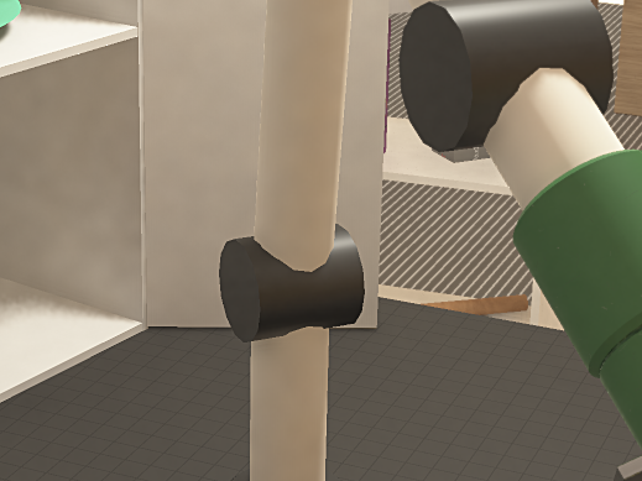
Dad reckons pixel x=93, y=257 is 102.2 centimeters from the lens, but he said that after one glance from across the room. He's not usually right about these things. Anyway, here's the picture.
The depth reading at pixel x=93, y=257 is 141.4 centimeters.
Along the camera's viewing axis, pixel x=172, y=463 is 119.8 centimeters out.
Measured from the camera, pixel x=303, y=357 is 103.6 centimeters away.
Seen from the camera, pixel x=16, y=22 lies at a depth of 131.8 centimeters.
